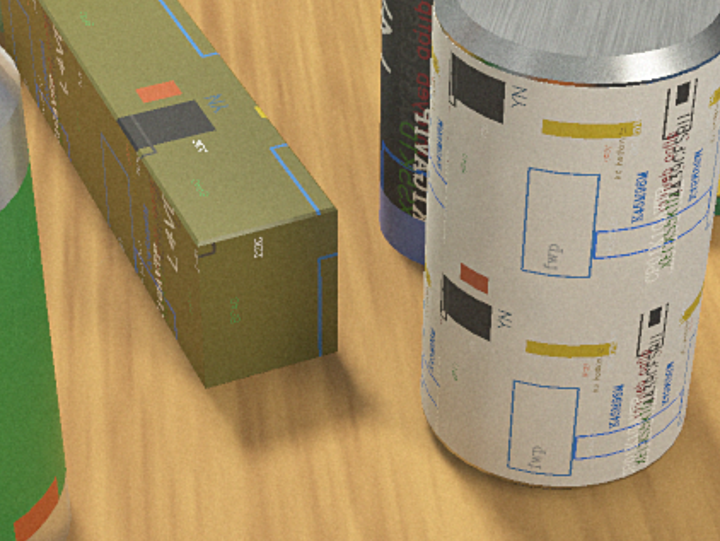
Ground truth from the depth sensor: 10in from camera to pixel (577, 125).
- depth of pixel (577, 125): 10in
